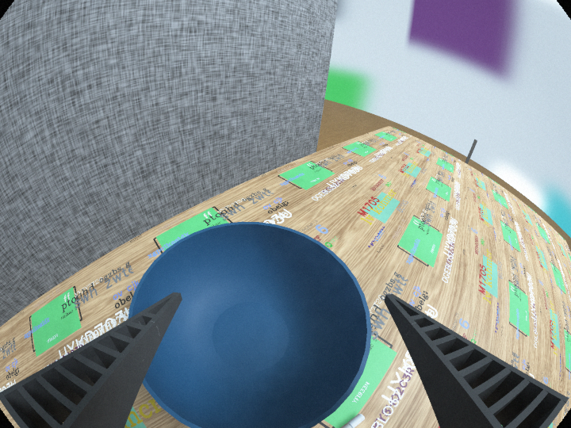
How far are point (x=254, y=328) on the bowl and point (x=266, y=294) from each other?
1.3 in.
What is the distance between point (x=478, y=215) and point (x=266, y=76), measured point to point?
28 in.
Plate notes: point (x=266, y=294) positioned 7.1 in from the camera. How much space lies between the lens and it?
7.1 in.
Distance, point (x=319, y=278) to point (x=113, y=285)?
8.2 in.
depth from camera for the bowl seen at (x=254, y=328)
6.2 in.
